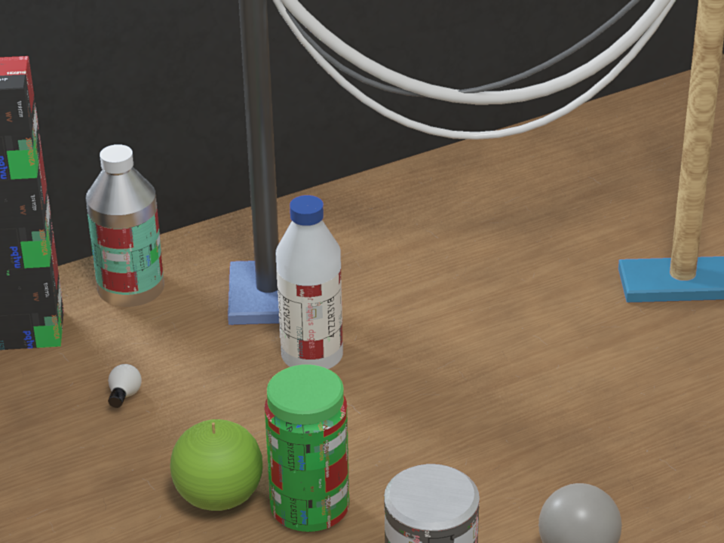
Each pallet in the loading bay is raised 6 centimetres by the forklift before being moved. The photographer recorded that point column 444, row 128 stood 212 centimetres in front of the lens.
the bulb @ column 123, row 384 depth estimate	157 centimetres.
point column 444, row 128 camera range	212 centimetres.
